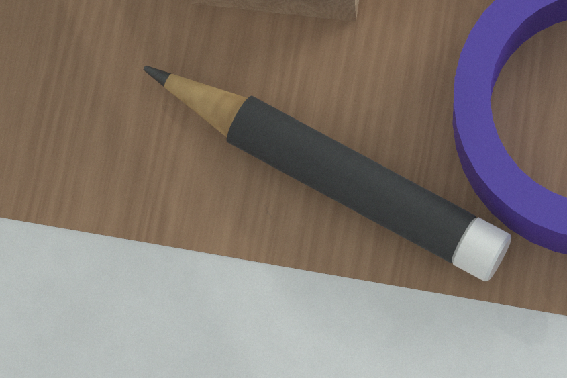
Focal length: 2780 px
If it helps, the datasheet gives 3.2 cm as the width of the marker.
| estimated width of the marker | 3.2 cm |
